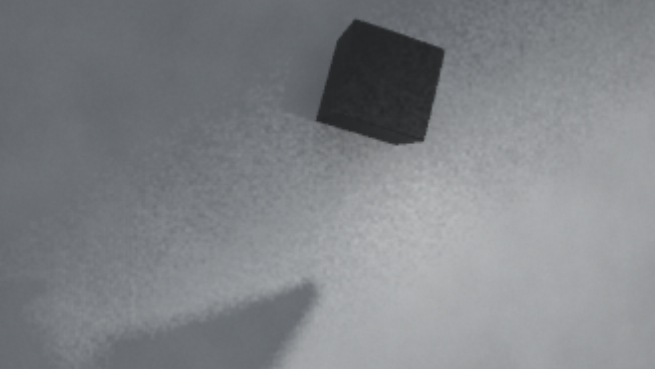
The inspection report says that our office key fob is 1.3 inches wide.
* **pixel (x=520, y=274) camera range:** 7.2 inches.
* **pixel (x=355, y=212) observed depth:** 6.7 inches.
